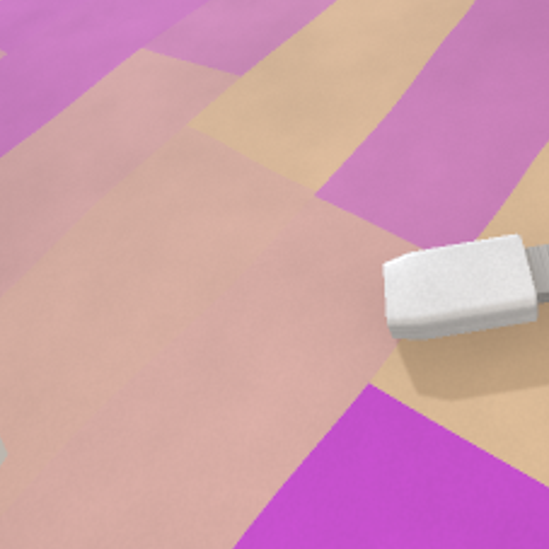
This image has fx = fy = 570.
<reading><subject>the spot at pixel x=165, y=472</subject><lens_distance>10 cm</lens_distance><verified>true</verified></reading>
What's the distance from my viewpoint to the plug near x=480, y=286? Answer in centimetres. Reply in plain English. 8.8 cm from the camera.
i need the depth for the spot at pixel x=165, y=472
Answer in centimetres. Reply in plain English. You said it's 10 cm.
